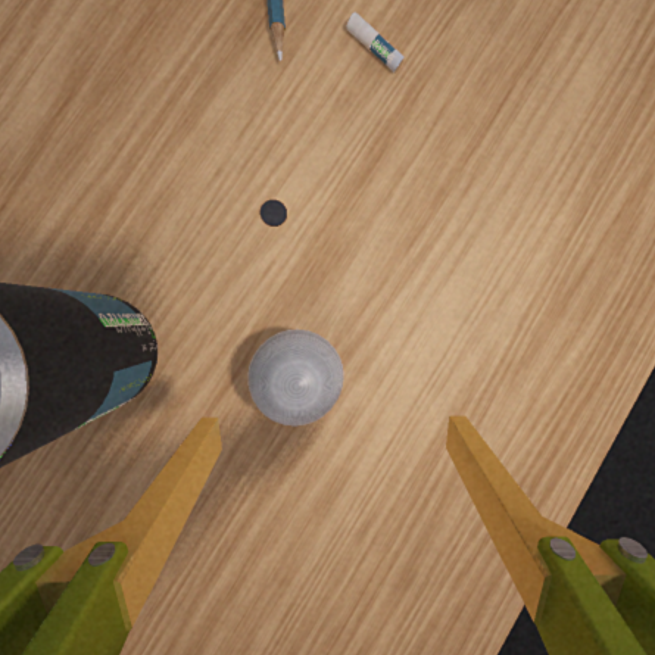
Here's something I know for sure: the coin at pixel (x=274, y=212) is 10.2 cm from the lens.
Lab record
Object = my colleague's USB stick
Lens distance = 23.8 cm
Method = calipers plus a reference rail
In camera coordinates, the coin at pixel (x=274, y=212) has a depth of 10.2 cm.
